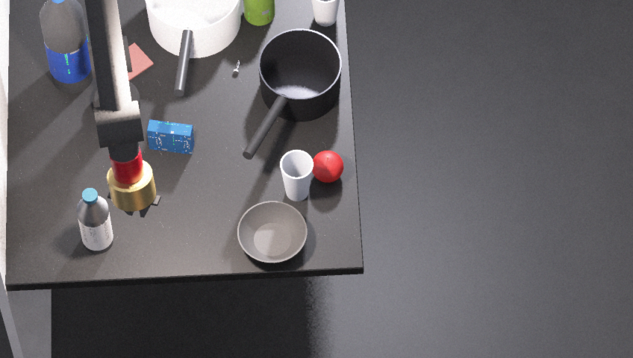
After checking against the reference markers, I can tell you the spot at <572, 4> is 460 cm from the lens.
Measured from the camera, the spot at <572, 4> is 460 cm away.
